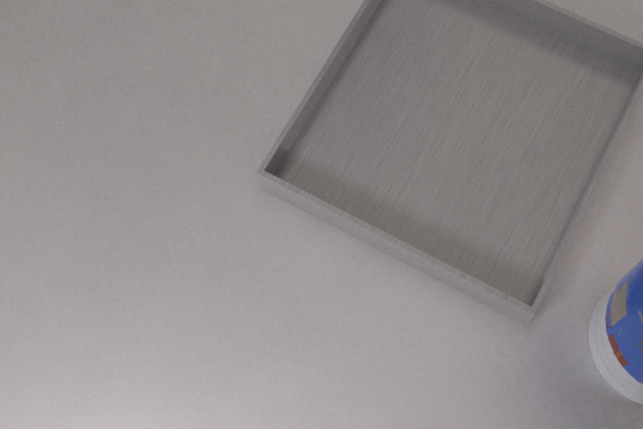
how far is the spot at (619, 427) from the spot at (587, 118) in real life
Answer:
0.219 m
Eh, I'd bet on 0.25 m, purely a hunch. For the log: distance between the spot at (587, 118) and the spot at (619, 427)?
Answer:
0.219 m
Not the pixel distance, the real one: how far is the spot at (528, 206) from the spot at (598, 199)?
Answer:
0.051 m
